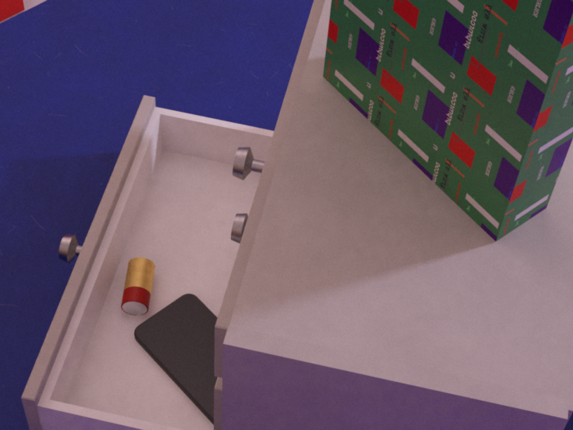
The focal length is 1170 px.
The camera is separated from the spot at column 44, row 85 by 1310 millimeters.
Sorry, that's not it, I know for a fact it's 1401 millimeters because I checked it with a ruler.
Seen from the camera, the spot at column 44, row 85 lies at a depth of 1401 millimeters.
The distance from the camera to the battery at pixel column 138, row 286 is 1181 millimeters.
